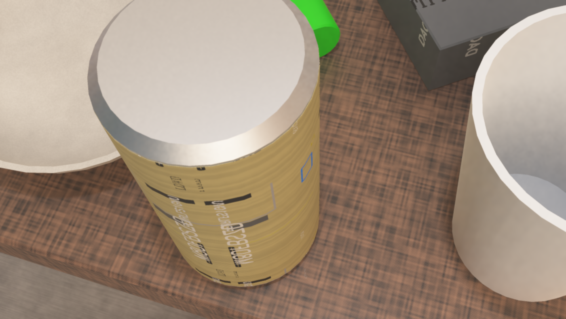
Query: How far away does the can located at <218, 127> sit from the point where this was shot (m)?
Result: ~0.158 m
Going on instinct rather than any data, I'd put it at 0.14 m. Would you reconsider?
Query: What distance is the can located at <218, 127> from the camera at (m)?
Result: ~0.158 m
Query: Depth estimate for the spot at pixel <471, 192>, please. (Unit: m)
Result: ~0.207 m
